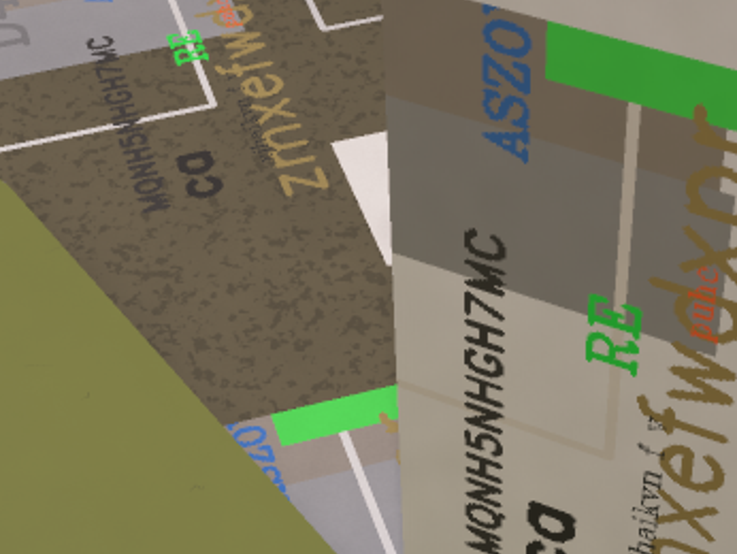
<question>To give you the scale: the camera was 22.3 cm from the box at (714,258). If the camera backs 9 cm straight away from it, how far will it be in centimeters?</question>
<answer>31.3 cm.</answer>
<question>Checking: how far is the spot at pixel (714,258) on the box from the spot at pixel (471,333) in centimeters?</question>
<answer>4 cm.</answer>
